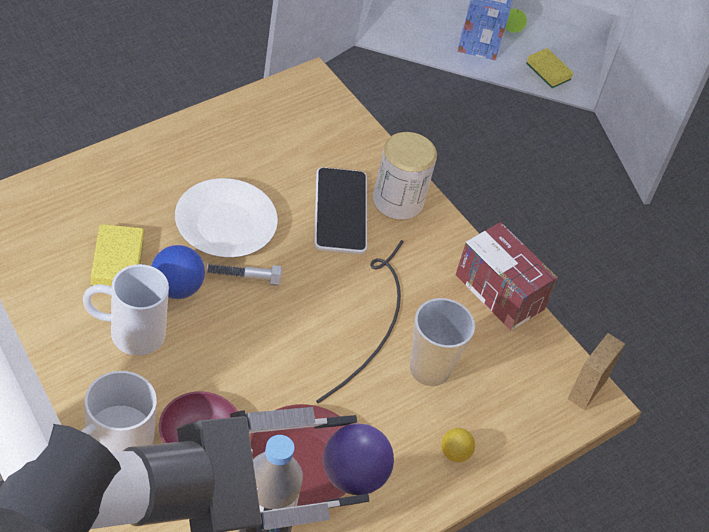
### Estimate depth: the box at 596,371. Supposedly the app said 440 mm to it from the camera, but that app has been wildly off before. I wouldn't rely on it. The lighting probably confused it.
~1787 mm.

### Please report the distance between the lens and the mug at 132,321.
~1749 mm.

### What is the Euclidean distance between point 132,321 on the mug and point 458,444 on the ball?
~430 mm.

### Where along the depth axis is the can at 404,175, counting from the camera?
~1933 mm.

